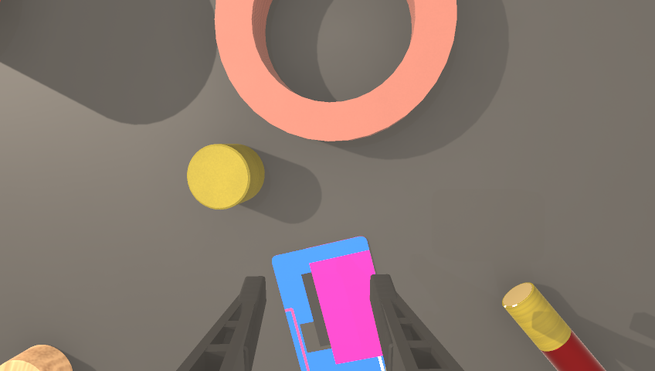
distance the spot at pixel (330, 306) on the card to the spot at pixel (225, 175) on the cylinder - 0.092m.
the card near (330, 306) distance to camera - 0.237m.
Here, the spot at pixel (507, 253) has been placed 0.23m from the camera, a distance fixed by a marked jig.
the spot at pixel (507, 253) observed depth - 0.23m.
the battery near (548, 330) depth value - 0.213m.
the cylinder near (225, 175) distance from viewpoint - 0.215m.
